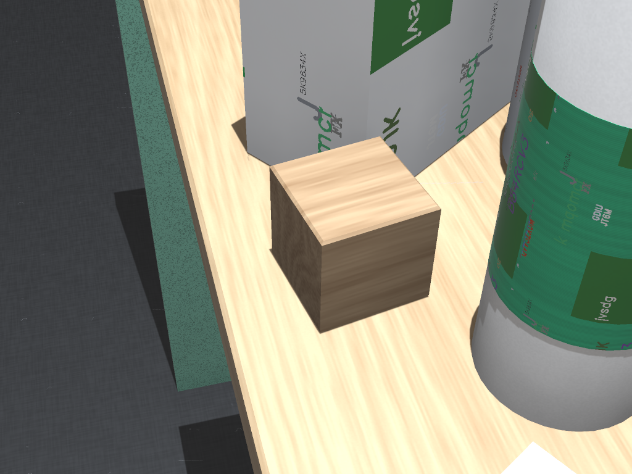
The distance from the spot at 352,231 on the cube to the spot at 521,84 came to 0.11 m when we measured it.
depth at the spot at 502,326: 0.272 m
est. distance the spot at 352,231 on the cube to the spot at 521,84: 0.11 m
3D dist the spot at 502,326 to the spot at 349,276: 0.054 m
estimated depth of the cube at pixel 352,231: 0.284 m
